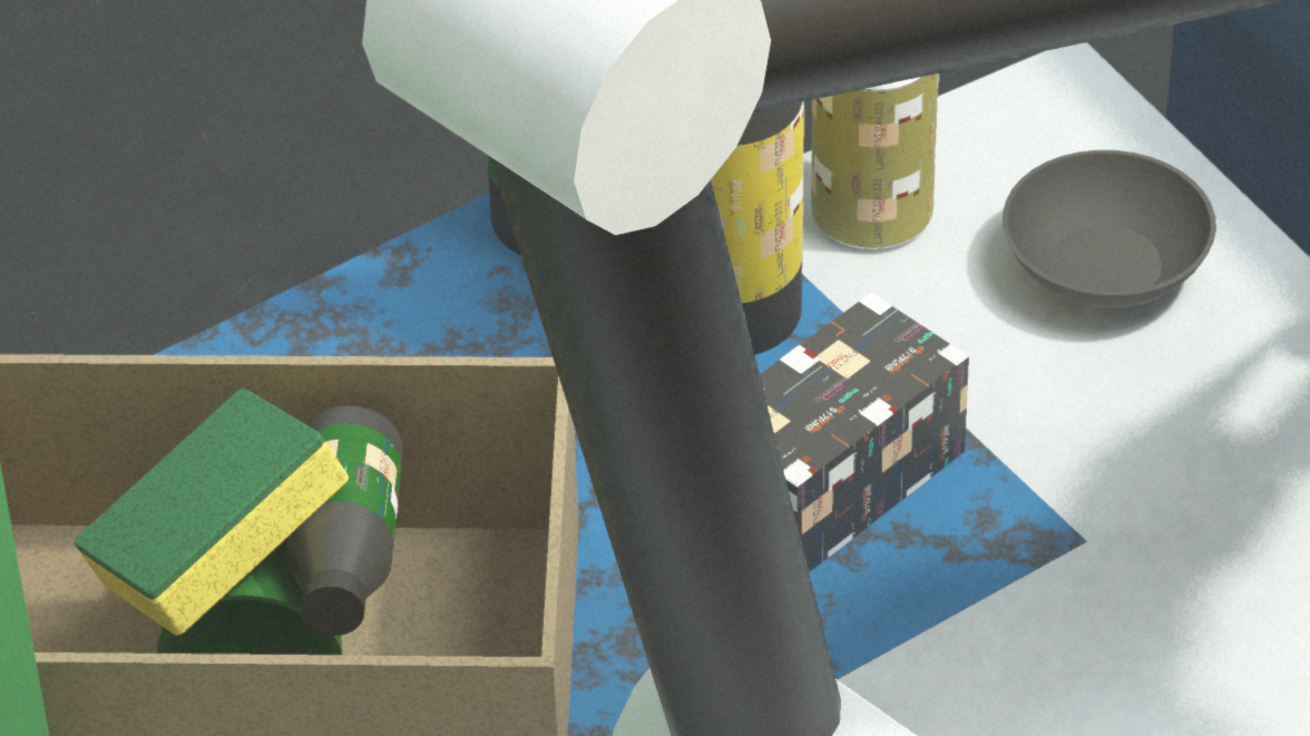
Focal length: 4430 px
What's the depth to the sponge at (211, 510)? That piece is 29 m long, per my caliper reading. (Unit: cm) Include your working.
29 m can't be right, so I'll go by the picture.
True size ≈ 11.8 cm
Edge pixels: (119, 595), (304, 424)
Size in the image = √((304 − 119)² + (595 − 424)²) = 252 px
Distance = focal length × true size / size in the image = 4430 × 11.8 / 252 = 207.4 cm
